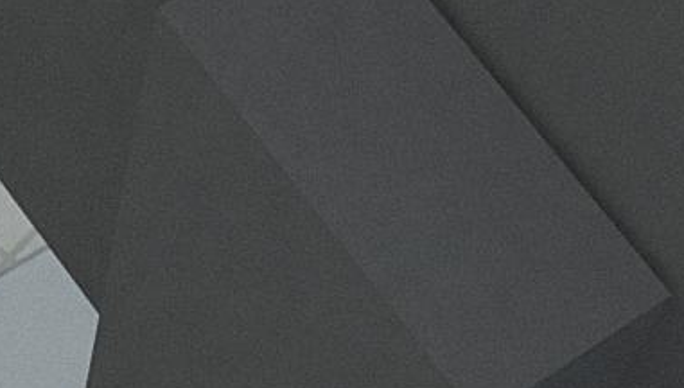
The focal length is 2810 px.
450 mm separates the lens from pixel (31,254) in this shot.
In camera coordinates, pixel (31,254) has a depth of 450 mm.
